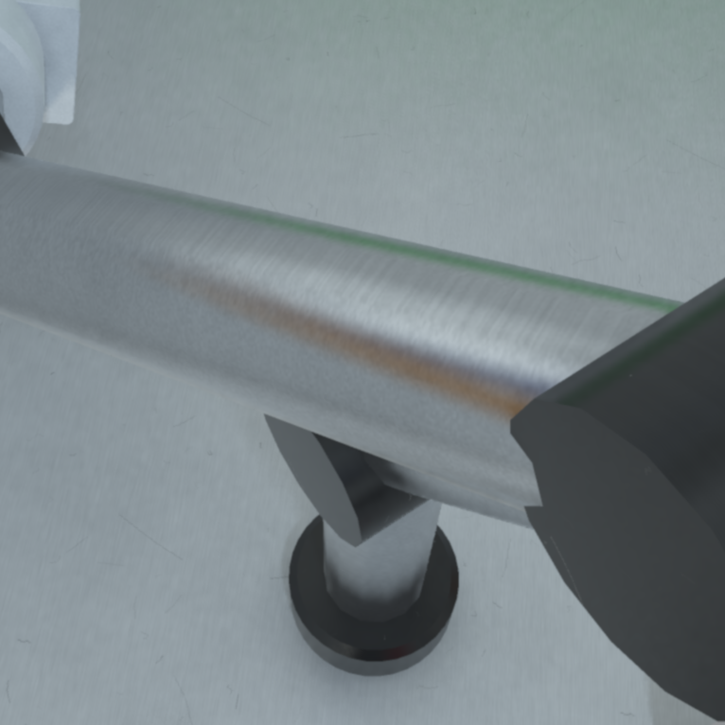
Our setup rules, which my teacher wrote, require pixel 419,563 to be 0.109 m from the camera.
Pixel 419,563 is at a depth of 0.422 m.
